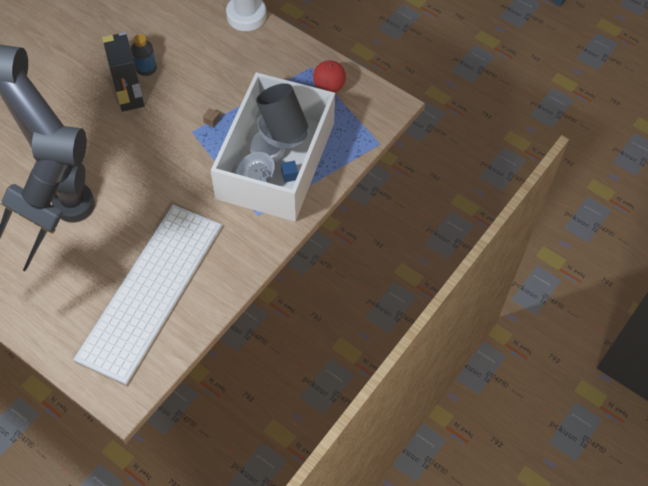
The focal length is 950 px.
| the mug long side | 0.14 meters |
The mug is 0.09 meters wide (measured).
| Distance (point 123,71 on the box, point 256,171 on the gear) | 0.4 meters |
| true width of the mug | 0.09 meters |
